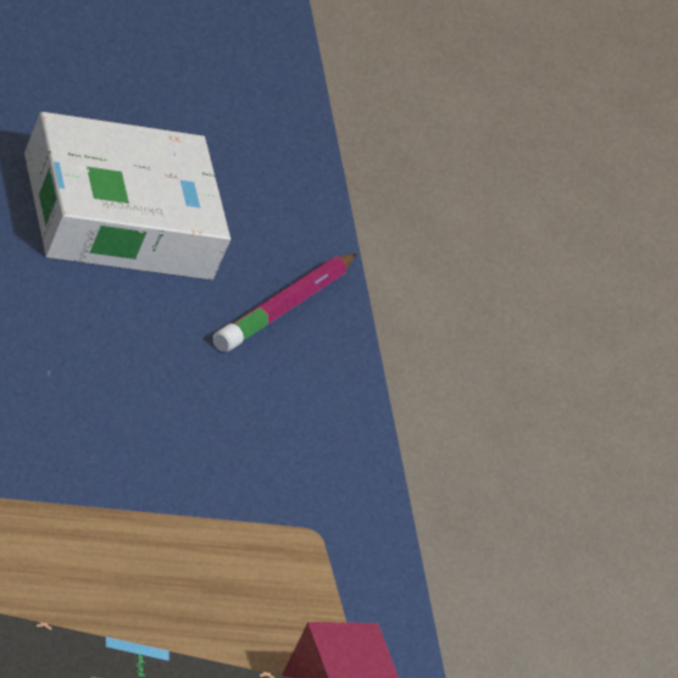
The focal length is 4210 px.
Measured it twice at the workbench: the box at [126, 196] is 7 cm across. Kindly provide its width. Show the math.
Physical size ~ 7.0 cm (as stated)
There's nothing to calculate: the width is 7.0 cm.
